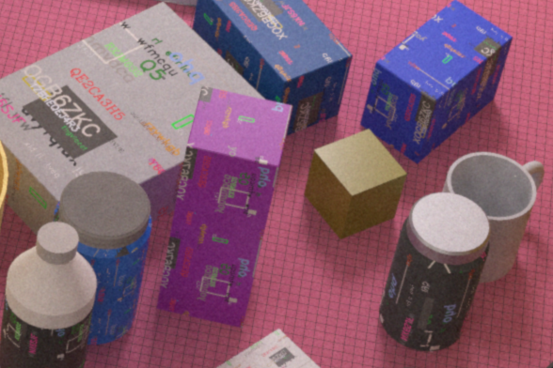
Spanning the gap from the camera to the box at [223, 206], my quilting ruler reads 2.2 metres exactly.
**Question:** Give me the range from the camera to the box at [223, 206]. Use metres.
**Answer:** 2.2 metres

